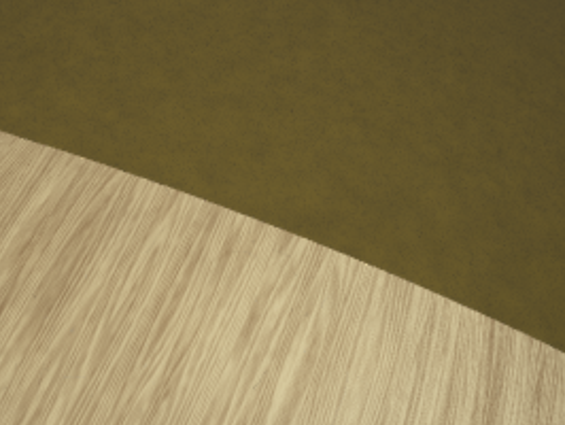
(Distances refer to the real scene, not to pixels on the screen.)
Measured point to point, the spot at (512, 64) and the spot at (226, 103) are 1.17 metres apart.
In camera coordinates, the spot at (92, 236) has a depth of 0.366 metres.
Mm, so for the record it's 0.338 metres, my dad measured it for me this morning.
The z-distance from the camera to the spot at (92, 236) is 0.338 metres.
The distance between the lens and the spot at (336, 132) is 1.262 metres.
